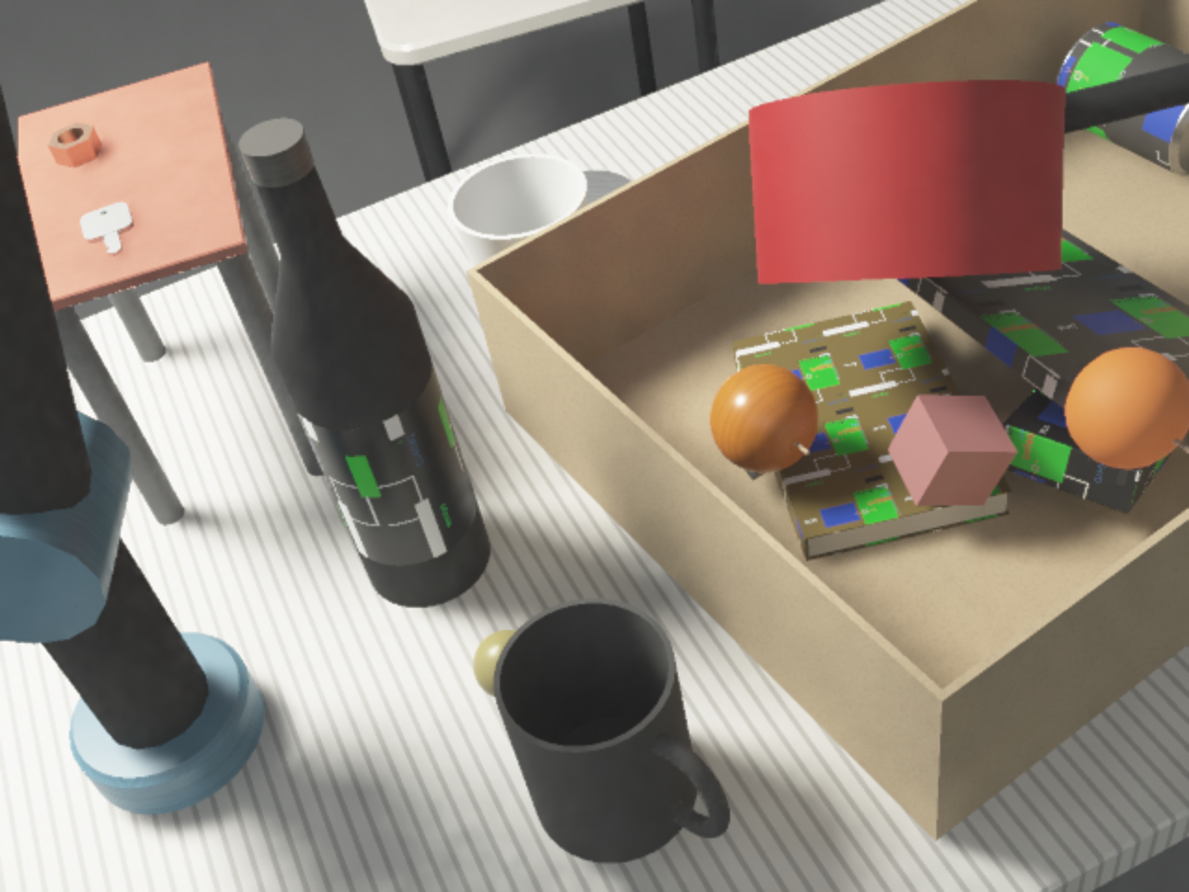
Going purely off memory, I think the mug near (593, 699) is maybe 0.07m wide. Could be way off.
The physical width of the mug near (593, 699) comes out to 0.08m.
